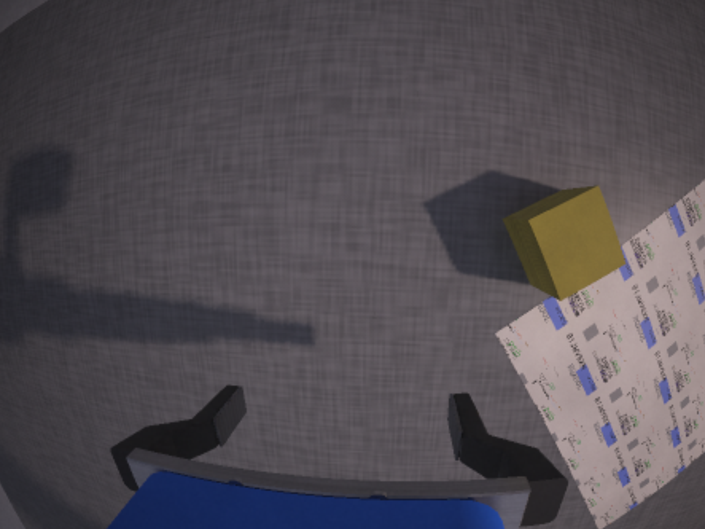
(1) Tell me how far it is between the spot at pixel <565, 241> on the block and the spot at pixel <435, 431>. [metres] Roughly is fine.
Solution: 0.13
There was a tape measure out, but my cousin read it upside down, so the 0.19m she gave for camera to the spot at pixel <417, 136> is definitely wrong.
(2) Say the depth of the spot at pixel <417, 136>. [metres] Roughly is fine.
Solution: 0.17
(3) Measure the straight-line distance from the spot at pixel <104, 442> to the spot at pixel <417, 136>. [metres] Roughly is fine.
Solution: 0.31
